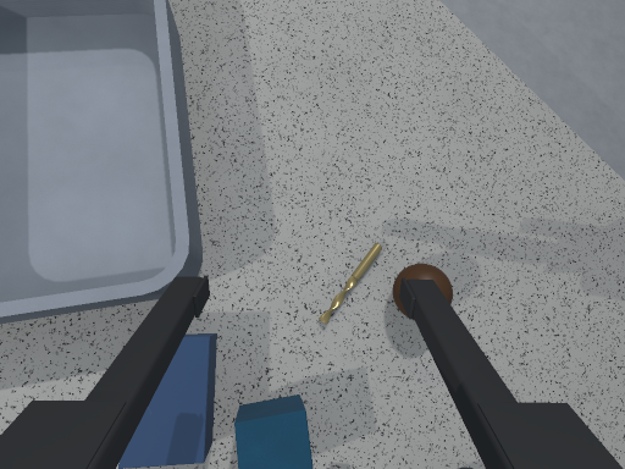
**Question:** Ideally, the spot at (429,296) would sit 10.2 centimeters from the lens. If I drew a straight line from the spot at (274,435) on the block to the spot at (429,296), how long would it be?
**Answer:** around 12.5 centimeters

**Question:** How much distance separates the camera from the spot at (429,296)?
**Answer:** around 13 centimeters

